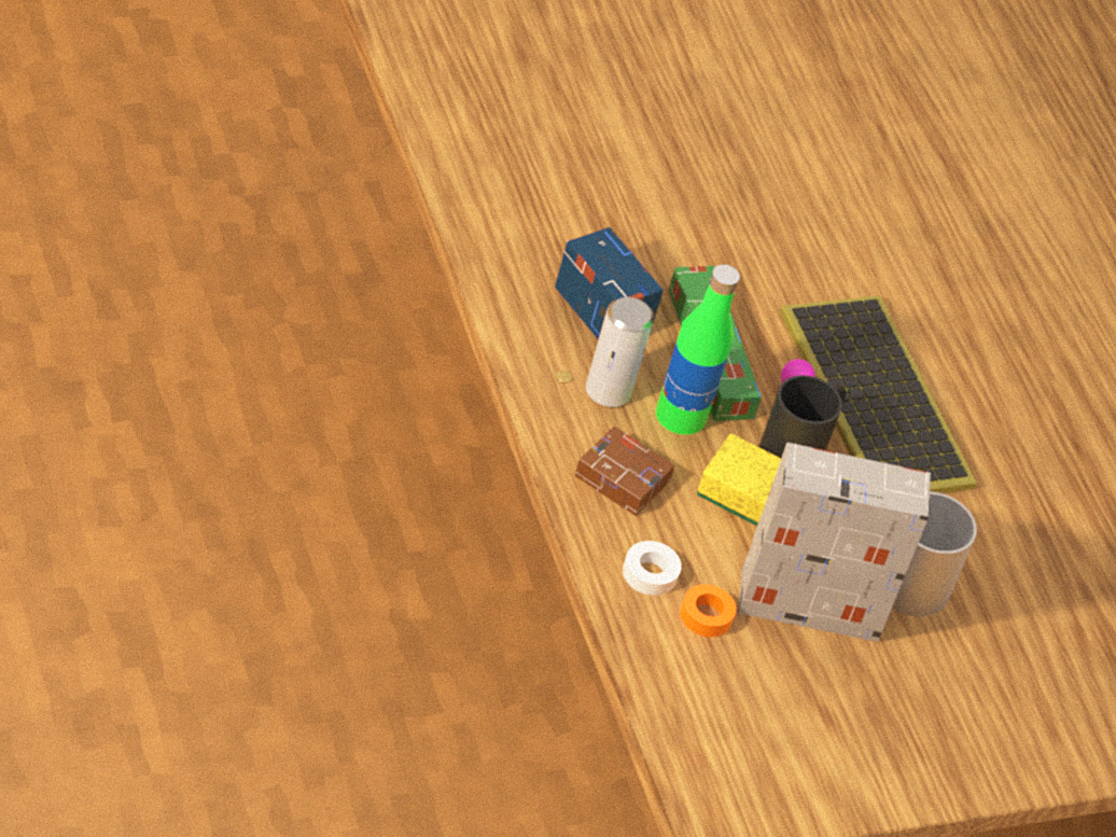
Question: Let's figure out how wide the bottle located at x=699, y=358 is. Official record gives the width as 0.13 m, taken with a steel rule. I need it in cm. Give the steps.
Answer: Physical size = 13.0 cm (from the question)
No estimate is needed, so the answer is 13.0 cm.
